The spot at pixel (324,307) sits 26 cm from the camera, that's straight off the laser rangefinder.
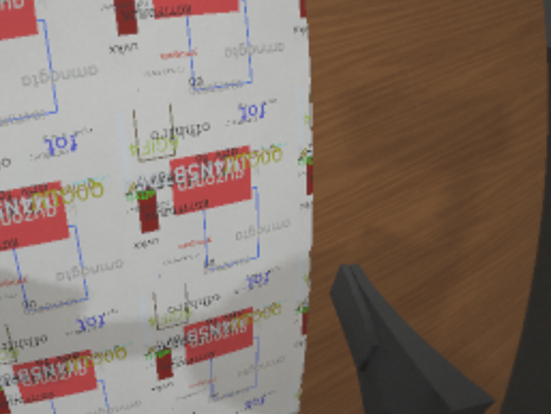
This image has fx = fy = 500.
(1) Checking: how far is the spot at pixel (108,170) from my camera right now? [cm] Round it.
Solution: 18 cm
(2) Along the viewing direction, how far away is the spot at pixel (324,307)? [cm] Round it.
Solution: 26 cm
